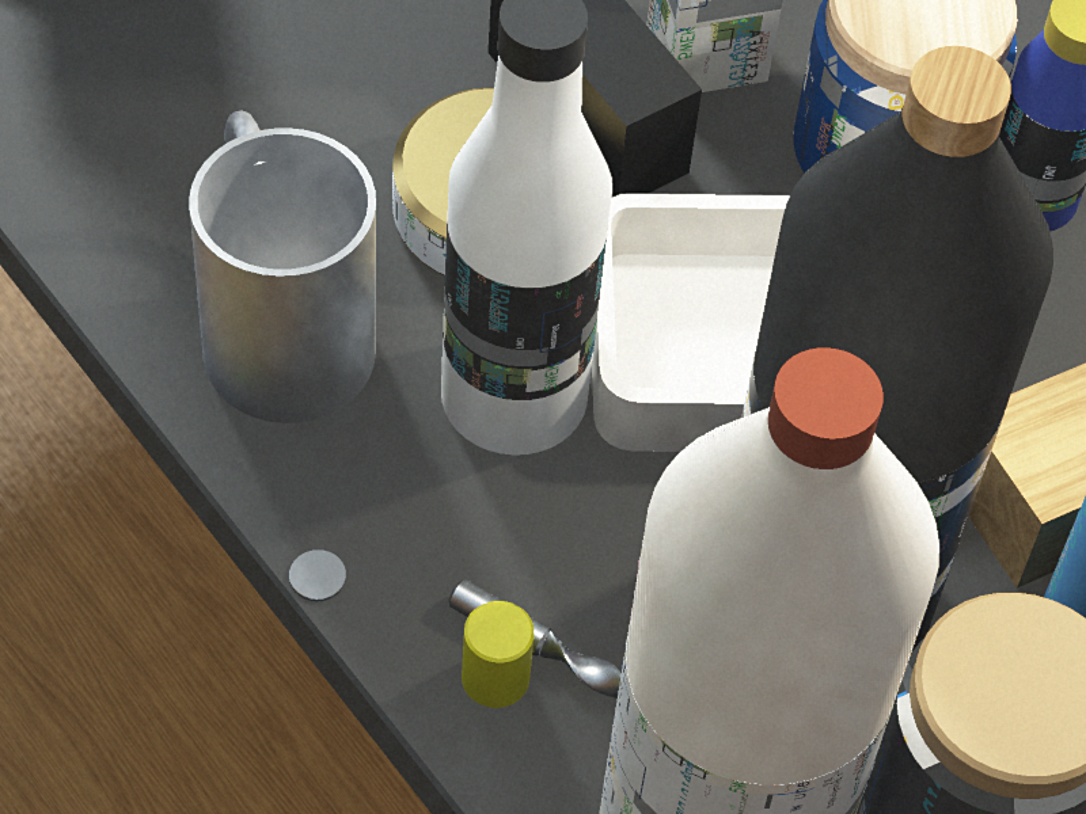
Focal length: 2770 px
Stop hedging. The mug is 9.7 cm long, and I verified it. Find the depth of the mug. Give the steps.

Real size: about 9.7 cm (given)
Edge pixels: (283, 129), (283, 422)
Apparent size = 422 - 129 = 293 px
Distance = focal length * real size / apparent size = 2770 * 9.7 / 293 = 91.7 cm
